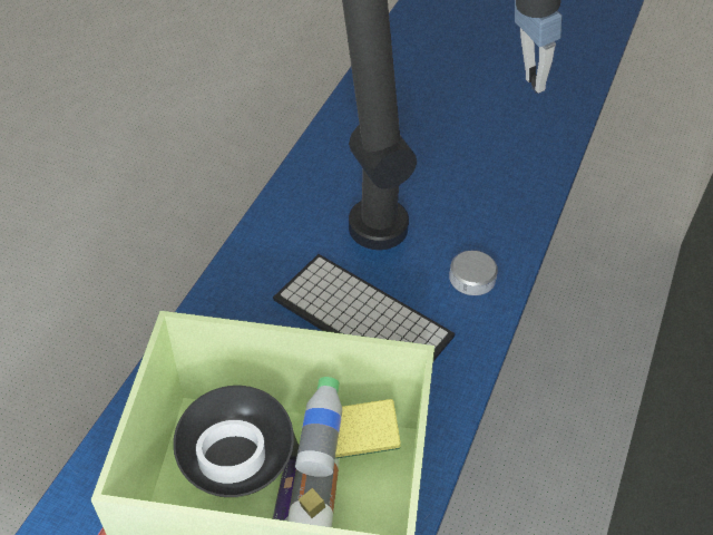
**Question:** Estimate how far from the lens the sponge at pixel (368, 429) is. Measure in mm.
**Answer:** Around 1242 millimeters.

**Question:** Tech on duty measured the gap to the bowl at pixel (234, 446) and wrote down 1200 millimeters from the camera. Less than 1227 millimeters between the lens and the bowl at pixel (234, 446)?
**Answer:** Yes.

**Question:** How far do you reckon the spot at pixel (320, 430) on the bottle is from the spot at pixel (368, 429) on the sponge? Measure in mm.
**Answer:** Around 83 millimeters.

